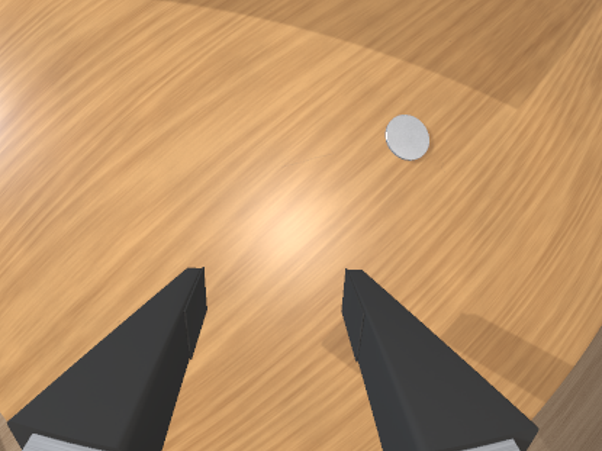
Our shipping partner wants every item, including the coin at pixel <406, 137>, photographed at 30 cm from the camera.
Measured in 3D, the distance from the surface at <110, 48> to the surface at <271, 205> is 12.2 cm.
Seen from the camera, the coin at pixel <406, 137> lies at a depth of 17.6 cm.
